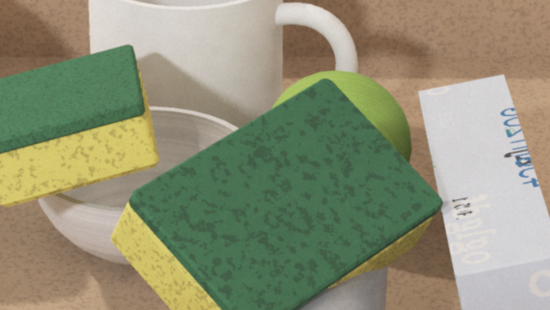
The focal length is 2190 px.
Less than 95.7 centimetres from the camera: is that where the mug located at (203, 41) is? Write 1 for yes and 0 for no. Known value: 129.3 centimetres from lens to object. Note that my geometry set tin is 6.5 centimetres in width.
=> 0
